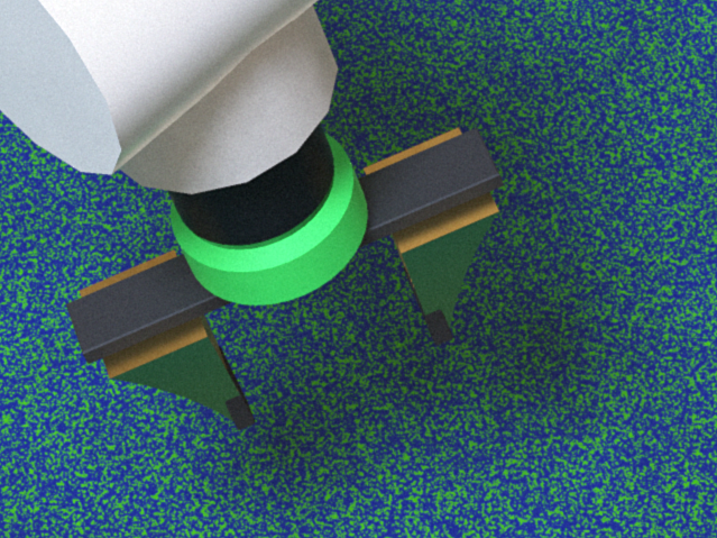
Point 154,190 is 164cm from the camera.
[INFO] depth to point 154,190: 164cm.
